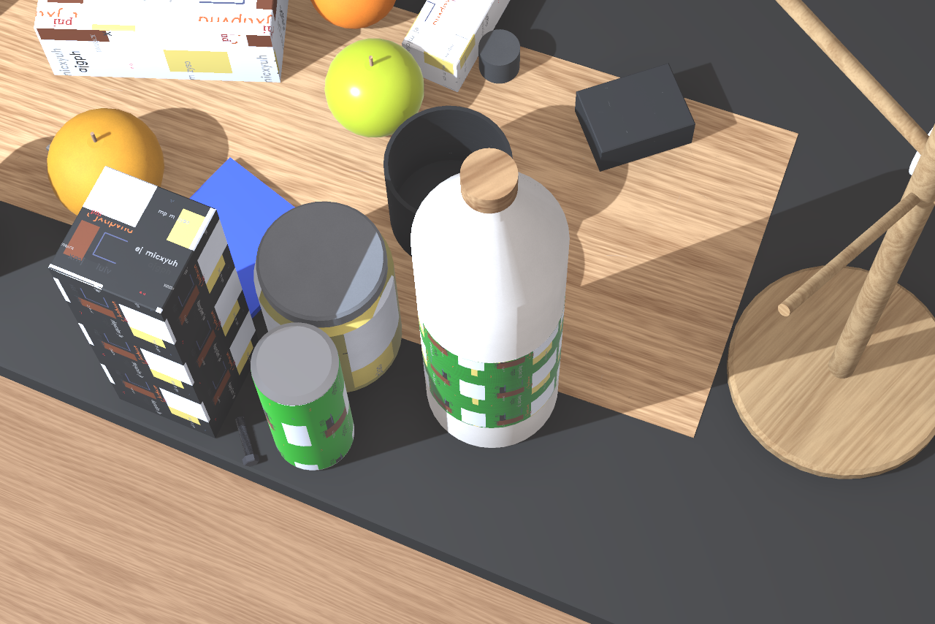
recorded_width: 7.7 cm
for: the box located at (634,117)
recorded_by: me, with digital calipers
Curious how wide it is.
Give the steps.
Real size = 7.7 cm (as stated)
No estimate is needed, so the answer is 7.7 cm.
